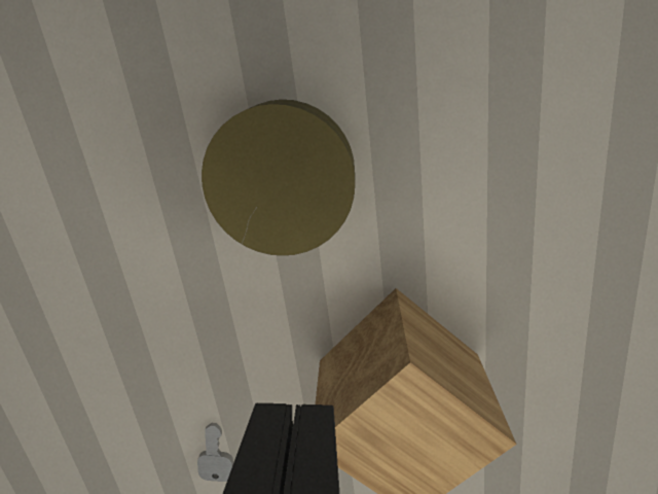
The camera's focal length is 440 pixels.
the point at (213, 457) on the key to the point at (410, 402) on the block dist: 5.5 inches
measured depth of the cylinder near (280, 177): 6.4 inches
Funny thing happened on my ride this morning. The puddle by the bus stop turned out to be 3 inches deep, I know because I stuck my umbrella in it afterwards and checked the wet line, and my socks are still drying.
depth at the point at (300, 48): 6.5 inches
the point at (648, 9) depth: 6.1 inches
